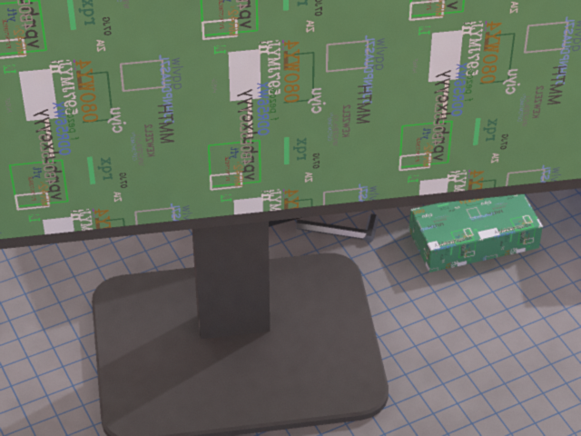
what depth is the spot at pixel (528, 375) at Approximately 1216 mm.
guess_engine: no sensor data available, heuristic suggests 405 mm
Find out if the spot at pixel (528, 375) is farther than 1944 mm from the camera No
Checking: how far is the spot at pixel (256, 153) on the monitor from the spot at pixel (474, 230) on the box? Close to 276 mm.
